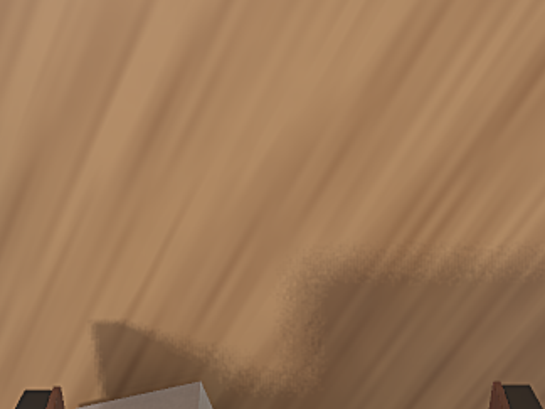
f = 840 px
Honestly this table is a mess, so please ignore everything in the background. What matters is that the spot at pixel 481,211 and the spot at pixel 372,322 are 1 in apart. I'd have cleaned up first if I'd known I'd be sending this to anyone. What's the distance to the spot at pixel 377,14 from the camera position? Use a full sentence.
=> The depth of the spot at pixel 377,14 is 4 in.
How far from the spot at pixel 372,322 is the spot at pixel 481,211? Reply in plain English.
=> Straight-line distance, the spot at pixel 481,211 to the spot at pixel 372,322: 1 in.
